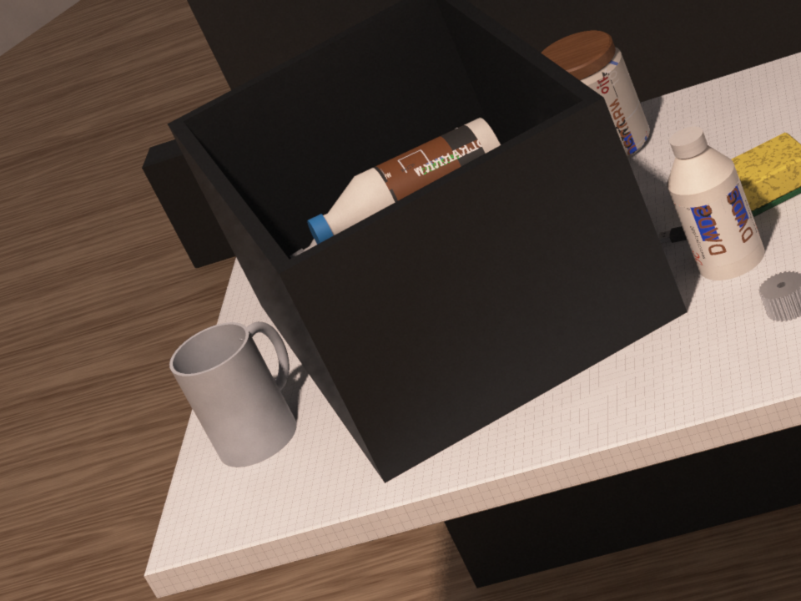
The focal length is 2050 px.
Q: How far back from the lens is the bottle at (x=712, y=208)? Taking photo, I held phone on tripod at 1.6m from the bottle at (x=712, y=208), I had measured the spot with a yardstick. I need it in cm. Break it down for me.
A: Depth = 160.0 cm, as given
Answer: 160.0 cm
